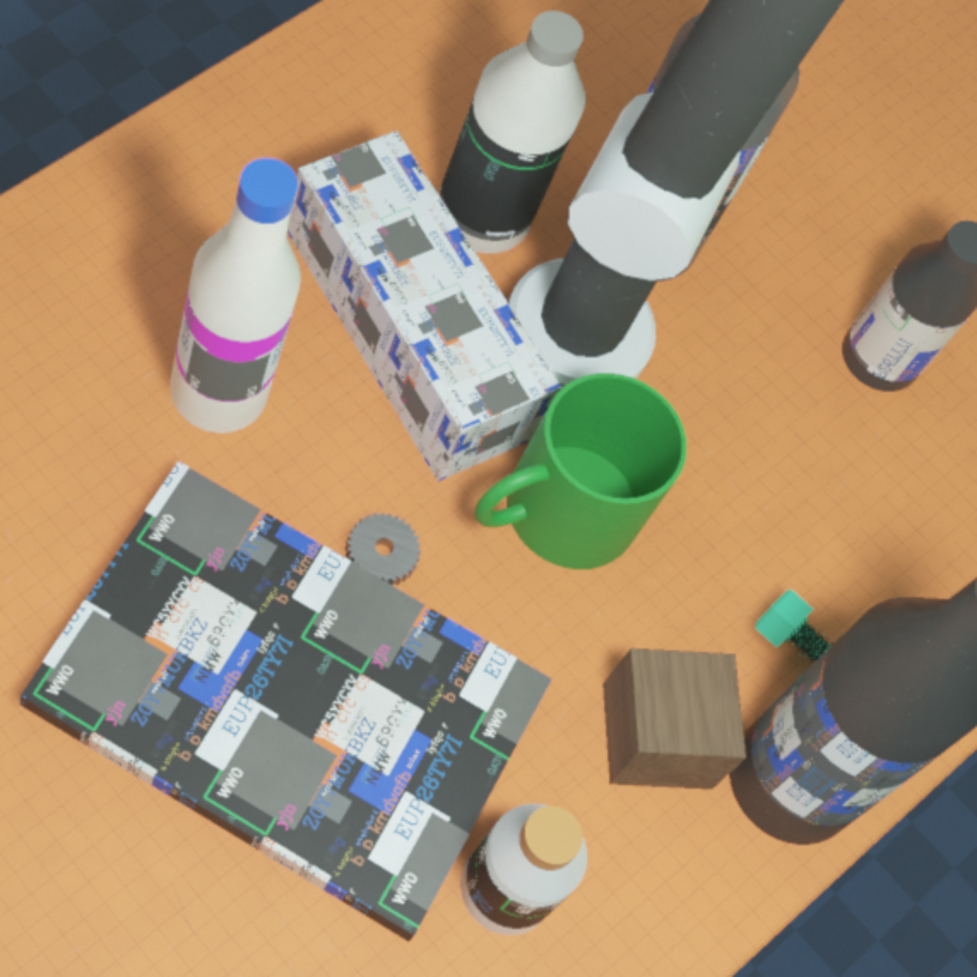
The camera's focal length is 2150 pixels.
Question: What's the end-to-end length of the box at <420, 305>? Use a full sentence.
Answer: Along its longest axis, the box at <420, 305> measures 20.9 cm.

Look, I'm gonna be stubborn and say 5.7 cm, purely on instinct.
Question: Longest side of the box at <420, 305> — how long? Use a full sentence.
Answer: The true length of the box at <420, 305>, not its pixel size, is 20.9 cm.

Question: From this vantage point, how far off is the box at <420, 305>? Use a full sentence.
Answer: The scene depth at the box at <420, 305> is 127.1 cm.

